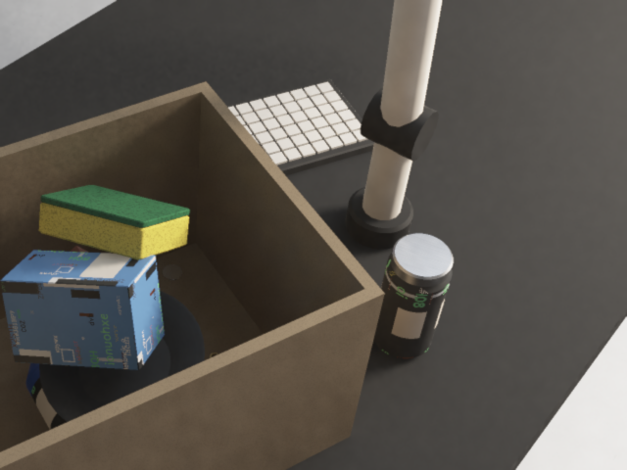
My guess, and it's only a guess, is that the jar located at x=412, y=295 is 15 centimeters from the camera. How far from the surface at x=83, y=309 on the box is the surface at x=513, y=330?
49.4 centimeters
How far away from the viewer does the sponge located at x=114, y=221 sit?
91.3 centimeters
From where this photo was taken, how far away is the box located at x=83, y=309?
88.1 centimeters
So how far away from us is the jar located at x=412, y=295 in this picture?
104.1 centimeters
